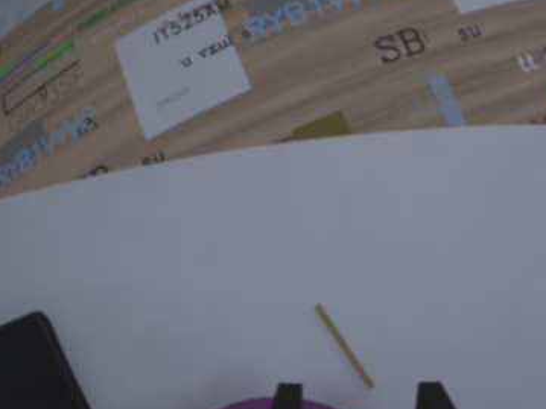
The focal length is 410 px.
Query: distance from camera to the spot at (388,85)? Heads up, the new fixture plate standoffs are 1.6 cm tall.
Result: Approximately 16.8 cm
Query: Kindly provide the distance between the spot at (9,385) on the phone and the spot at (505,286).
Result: Approximately 27 cm
